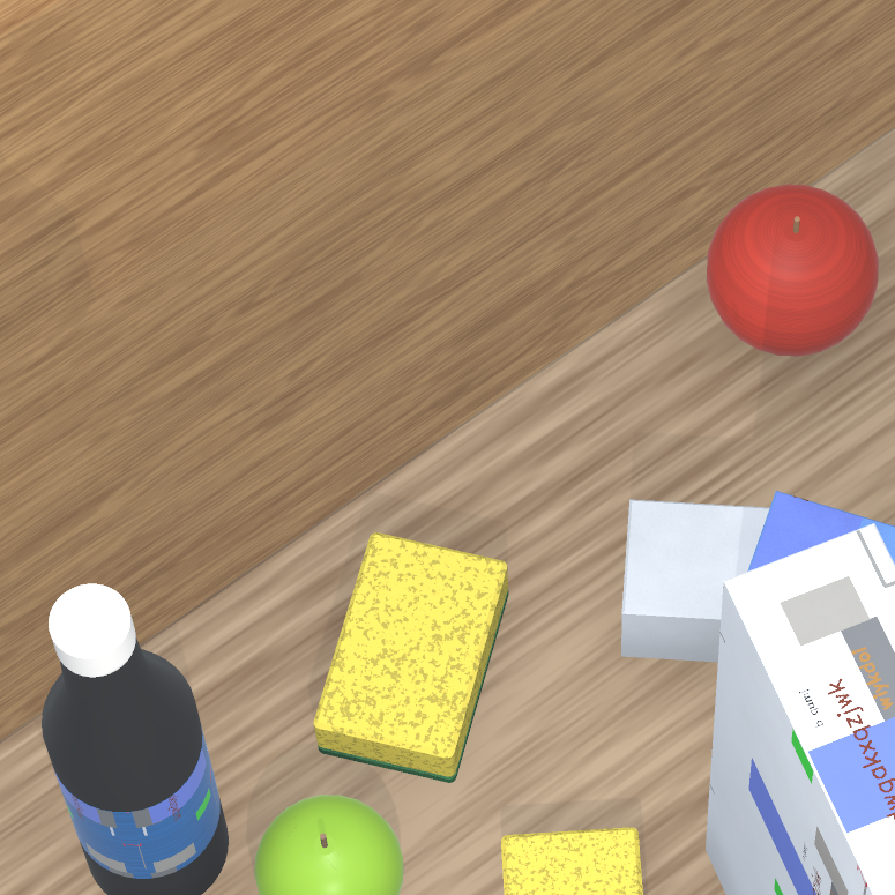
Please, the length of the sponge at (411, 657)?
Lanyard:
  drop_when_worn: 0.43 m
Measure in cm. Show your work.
Depth ≈ 160.4 cm
Opposite edges: (380, 766), (442, 547)
Size in pixels = √((442 − 380)² + (766 − 547)²) = 228 px
Focal length ≈ 3780 px
Physical size = depth × size in pixels ÷ focal length = 160.4 × 228 ÷ 3780 = 9.7 cm
